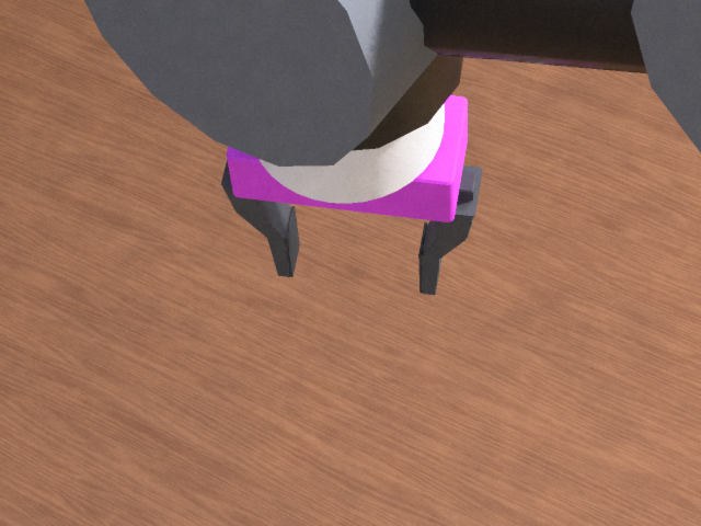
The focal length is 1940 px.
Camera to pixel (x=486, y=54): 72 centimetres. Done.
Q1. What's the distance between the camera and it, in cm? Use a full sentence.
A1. Pixel (x=486, y=54) has a depth from the camera of 72 centimetres.

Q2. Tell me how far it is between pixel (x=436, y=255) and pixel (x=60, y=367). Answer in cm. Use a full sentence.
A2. From pixel (x=436, y=255) to pixel (x=60, y=367) it is 210.7 centimetres.

